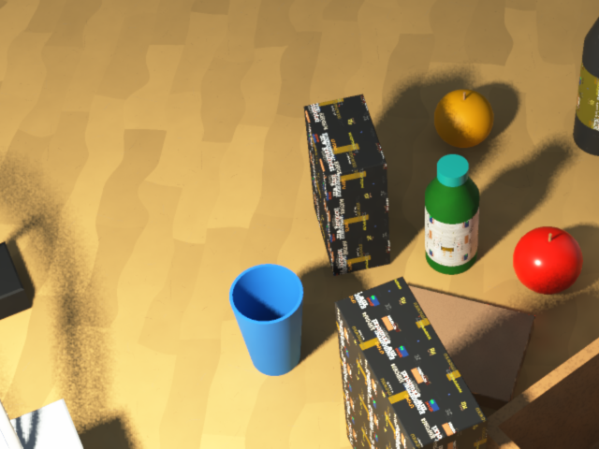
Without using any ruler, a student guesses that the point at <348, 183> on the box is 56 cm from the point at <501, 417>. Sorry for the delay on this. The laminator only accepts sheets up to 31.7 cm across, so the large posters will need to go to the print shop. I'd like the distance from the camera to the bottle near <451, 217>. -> Its depth is about 133 cm.
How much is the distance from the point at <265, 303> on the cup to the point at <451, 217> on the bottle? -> approx 19.8 cm
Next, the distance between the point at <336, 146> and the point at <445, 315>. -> About 19.9 cm, straight-line.
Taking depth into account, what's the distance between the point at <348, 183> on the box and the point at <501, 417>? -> They're about 30.3 cm apart.
